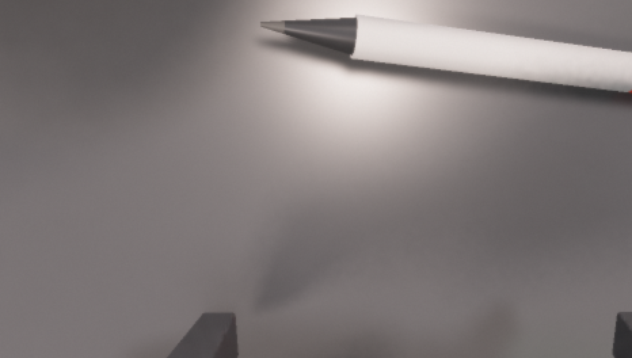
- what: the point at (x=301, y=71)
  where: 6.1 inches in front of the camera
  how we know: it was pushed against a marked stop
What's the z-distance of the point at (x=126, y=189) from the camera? 5.7 inches.
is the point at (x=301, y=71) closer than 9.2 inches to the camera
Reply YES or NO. YES
